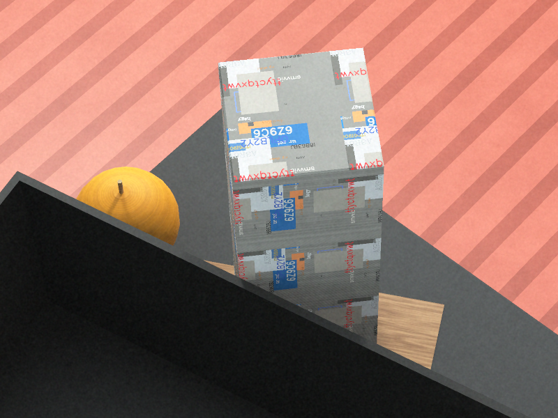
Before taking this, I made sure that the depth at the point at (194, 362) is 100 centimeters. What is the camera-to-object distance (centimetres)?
That's 100 centimetres.
